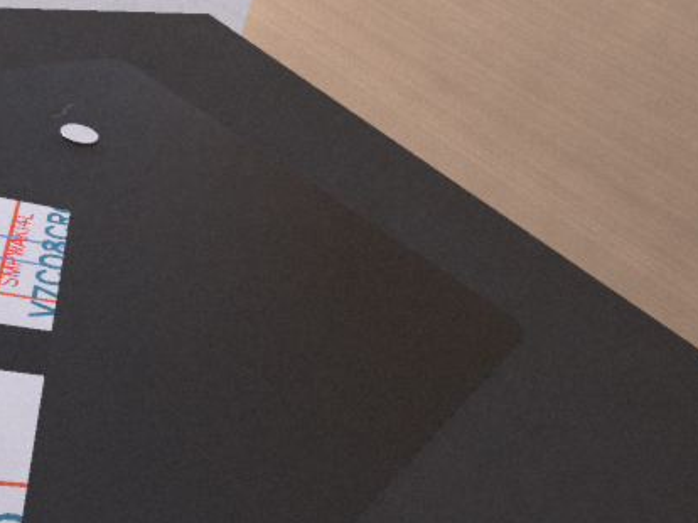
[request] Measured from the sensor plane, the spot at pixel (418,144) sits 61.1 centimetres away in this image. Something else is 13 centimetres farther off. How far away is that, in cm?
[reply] 74.1
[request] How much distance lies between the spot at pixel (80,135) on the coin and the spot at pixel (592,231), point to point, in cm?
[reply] 34
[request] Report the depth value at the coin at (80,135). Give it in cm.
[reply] 39.6
